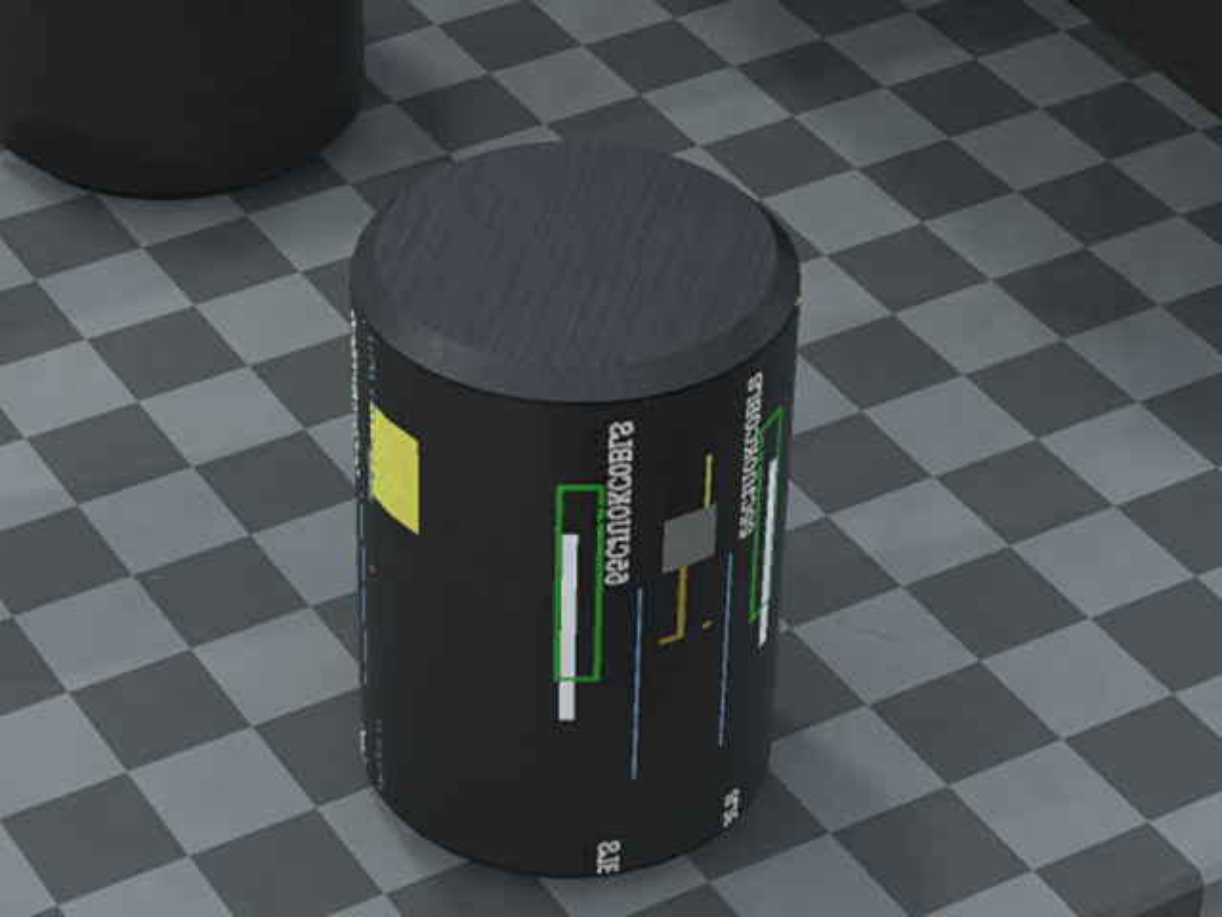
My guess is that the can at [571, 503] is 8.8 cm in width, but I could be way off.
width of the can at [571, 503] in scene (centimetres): 7.2
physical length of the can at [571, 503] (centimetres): 12.6
